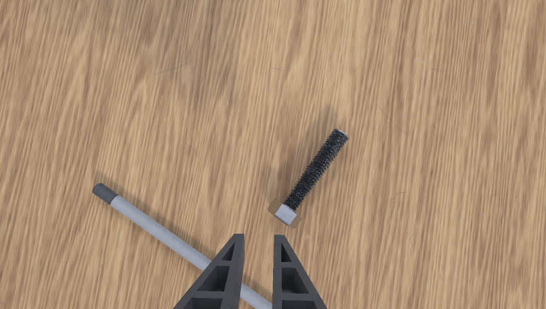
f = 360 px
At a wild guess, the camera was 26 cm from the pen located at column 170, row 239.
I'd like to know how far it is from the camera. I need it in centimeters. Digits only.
22.5
